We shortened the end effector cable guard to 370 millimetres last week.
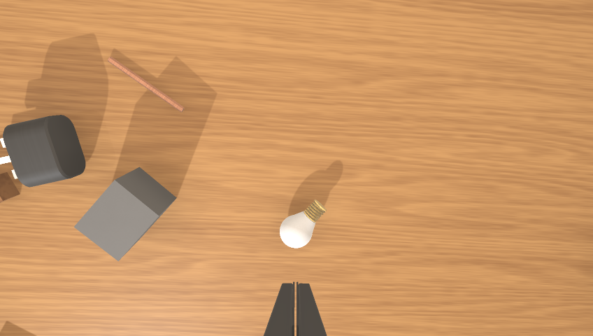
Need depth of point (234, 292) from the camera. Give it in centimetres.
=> 29.5
